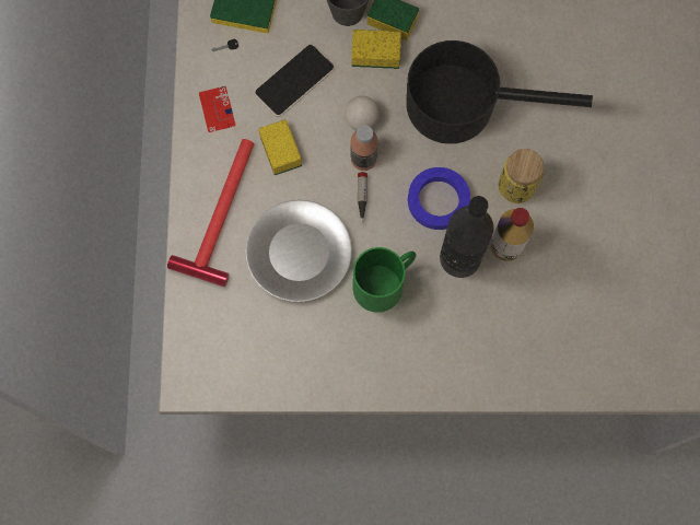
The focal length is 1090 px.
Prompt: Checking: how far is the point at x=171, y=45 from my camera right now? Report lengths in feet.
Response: The point at x=171, y=45 sits about 9.3 ft away.

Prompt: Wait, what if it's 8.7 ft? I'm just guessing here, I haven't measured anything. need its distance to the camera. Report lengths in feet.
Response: The camera is 9.3 ft from the point at x=171, y=45.

